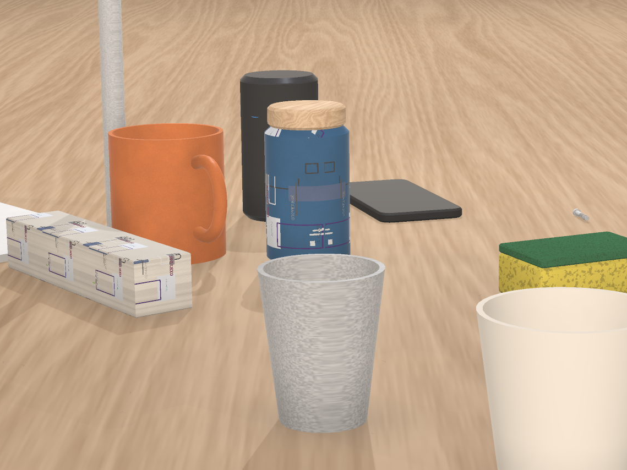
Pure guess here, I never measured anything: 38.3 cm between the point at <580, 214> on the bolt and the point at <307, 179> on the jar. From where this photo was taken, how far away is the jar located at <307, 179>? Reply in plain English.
Somewhere near 124.9 cm.
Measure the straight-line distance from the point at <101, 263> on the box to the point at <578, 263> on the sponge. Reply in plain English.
Around 32.3 cm, point to point.
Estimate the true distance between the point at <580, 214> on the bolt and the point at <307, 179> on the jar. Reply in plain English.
Looks like 29.7 cm.
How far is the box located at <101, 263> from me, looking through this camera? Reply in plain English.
I'd estimate 116.7 cm.
